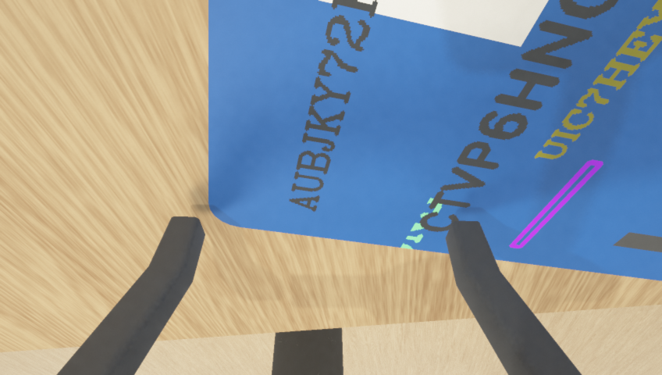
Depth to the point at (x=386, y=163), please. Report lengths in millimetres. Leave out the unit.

129

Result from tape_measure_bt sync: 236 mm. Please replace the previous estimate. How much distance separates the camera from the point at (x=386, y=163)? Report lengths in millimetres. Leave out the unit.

236

